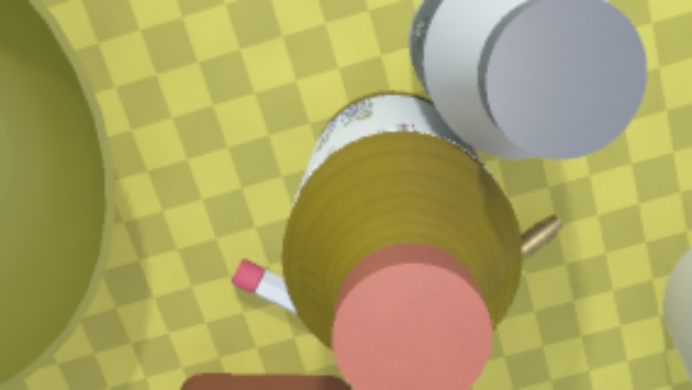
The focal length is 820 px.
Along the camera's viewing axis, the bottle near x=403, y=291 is 5.9 inches out.
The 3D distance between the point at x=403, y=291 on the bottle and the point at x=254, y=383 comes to 7.2 inches.
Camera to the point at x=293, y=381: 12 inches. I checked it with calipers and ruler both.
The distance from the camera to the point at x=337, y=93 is 11.3 inches.
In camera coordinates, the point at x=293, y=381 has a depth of 12 inches.
